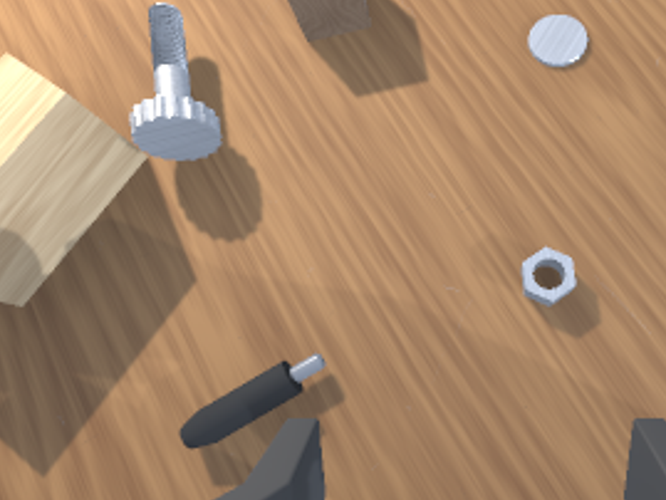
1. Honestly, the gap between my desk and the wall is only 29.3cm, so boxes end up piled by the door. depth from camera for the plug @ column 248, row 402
17.1cm
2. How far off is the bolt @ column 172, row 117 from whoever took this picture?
19.4cm
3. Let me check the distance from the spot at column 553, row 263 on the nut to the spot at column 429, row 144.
6.4cm
